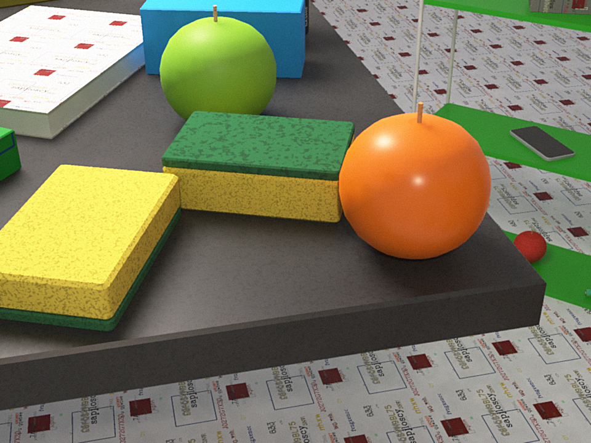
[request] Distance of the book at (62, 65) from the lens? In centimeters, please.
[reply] 62
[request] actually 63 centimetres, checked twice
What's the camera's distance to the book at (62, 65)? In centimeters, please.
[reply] 63
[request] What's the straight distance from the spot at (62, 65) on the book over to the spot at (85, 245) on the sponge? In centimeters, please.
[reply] 27
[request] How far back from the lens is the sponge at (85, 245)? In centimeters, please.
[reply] 41
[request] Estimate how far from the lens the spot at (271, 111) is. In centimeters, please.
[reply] 60
